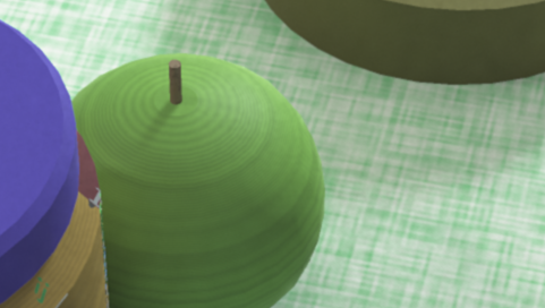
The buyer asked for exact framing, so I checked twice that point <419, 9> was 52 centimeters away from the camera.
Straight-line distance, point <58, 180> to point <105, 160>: 6.8 centimeters.
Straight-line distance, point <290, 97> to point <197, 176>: 9.4 centimeters.
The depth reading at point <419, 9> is 52 centimeters.
